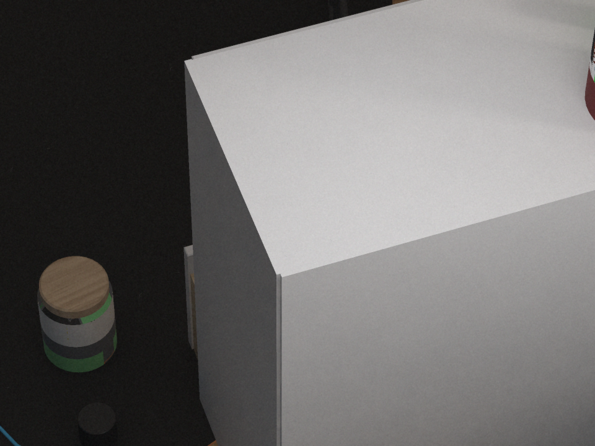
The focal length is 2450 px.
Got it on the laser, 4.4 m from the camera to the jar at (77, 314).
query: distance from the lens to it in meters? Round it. 4.4
